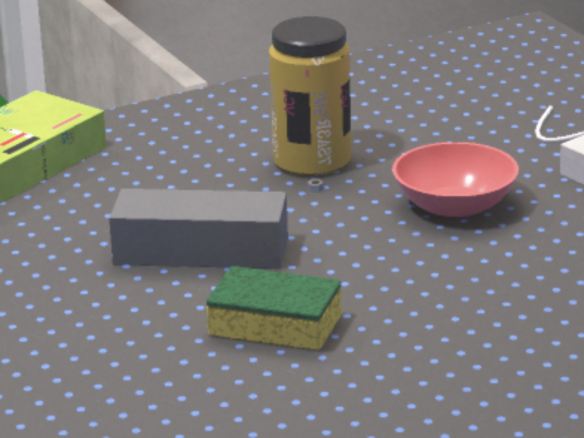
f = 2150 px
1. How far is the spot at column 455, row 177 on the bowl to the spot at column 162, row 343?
0.37 m
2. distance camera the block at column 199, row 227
1.83 m
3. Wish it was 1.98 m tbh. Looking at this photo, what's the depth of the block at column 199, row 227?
1.83 m
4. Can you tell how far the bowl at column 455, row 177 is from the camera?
1.97 m
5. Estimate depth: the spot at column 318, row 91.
1.96 m
